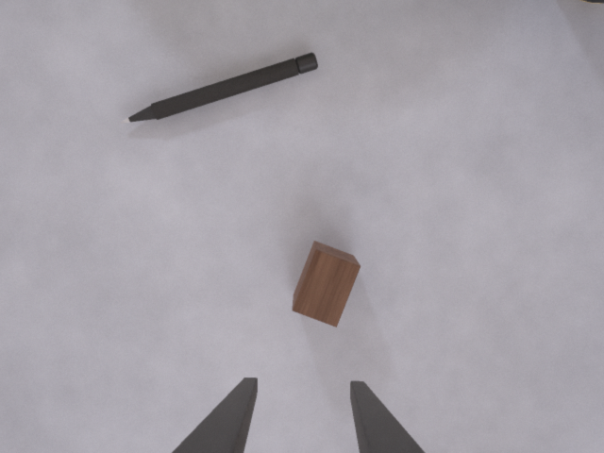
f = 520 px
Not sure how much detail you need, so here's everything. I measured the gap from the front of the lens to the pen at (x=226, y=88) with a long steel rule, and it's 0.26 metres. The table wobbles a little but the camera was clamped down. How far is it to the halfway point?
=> It works out to 0.13 metres.
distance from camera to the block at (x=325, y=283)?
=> 0.242 metres from the camera.
